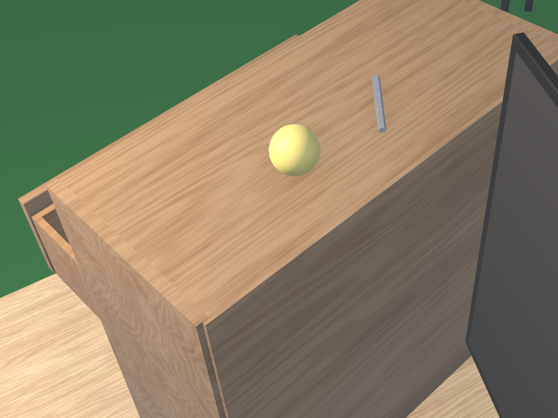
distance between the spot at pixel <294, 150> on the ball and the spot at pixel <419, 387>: 16.1 inches
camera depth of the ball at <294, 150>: 23.3 inches
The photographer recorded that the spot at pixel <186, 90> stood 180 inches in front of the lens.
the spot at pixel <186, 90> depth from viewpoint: 180 inches
